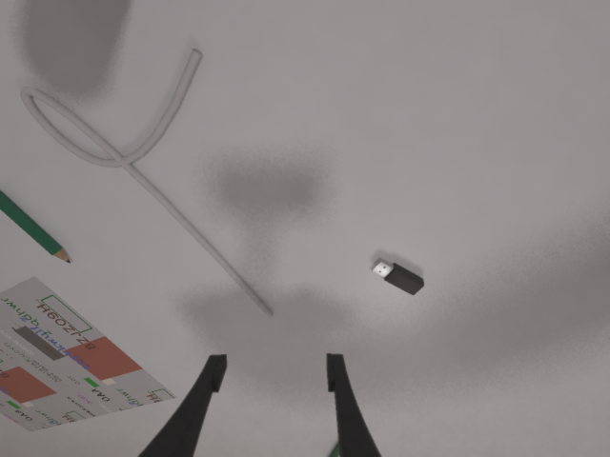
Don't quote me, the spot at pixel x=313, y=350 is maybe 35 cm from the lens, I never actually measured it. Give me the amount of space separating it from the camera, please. 37 cm
